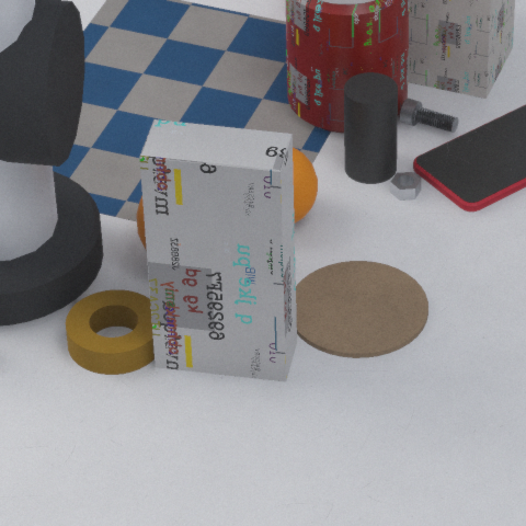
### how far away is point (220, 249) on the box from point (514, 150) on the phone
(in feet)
1 ft.

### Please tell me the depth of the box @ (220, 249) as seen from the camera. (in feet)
5 ft.

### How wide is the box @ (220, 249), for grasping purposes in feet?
0.3 ft.

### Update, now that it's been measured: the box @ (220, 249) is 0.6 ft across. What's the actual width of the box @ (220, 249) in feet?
0.6 ft.

